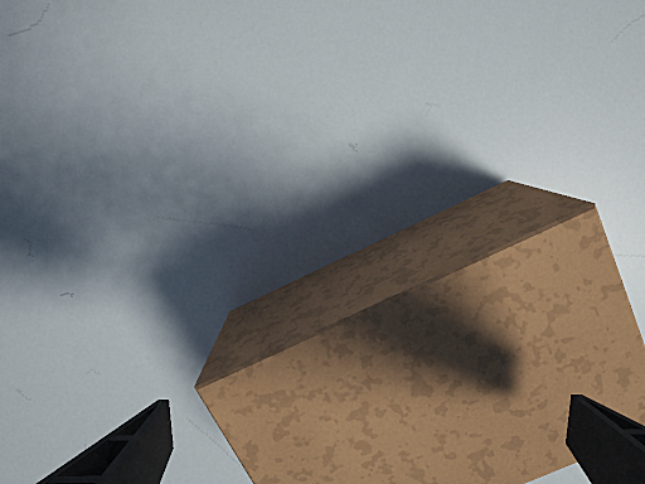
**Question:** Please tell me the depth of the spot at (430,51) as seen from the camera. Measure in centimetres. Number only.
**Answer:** 15.3

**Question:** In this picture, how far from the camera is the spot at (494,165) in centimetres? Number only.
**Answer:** 16.2

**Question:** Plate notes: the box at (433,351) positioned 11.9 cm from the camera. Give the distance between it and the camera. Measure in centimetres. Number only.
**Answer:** 11.9

